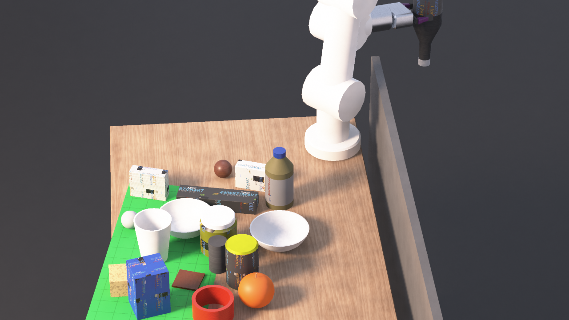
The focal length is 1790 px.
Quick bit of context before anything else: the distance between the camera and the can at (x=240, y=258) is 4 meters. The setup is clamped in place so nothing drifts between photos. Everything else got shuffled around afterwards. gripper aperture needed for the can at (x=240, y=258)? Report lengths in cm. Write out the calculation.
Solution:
Depth = 400.0 cm (given)
Endpoints: (226, 262), (258, 262)
Size in the image = 258 − 226 = 32 px
Real size = depth × size in the image ÷ focal length = 400.0 × 32 ÷ 1790 = 7.2 cm
